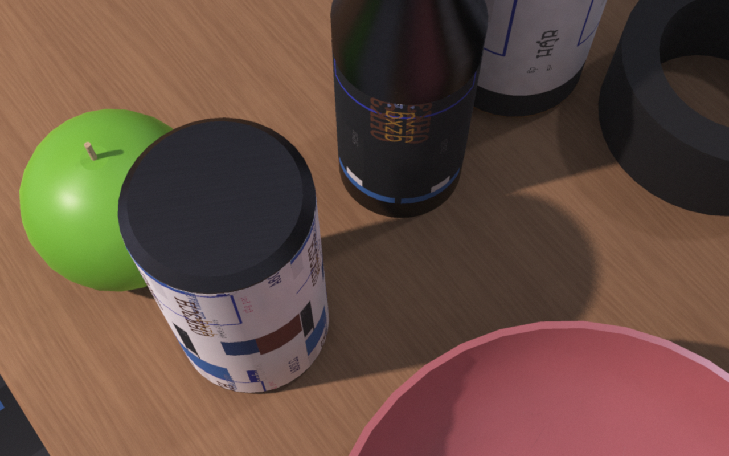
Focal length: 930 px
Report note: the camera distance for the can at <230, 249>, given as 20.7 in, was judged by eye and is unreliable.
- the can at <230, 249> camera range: 11.7 in
